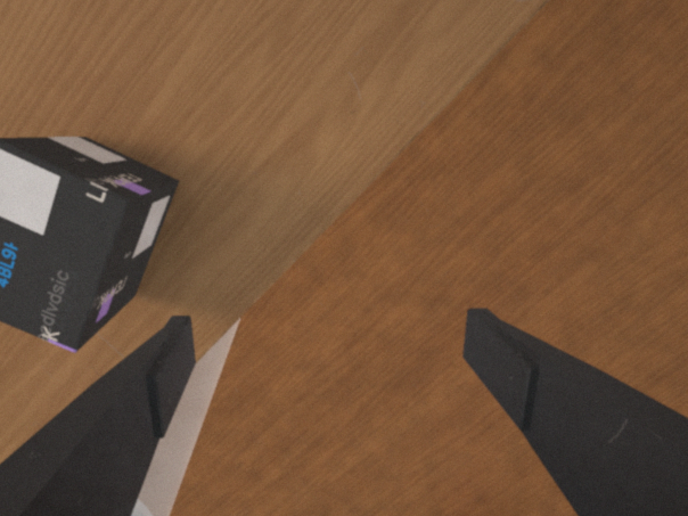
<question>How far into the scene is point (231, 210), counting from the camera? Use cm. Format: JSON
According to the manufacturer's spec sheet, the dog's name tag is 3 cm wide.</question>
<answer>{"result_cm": 22.8}</answer>
